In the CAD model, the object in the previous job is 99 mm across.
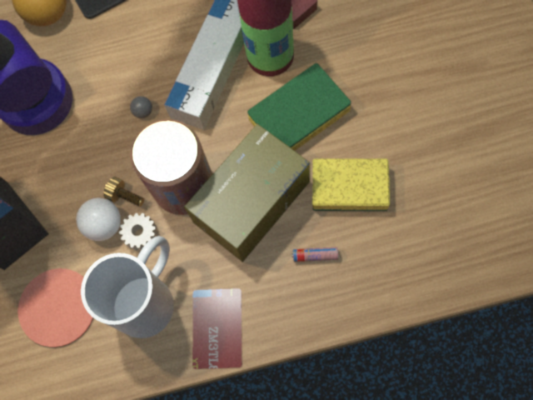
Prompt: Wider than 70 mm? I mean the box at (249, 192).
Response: Yes

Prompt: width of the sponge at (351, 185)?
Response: 58 mm

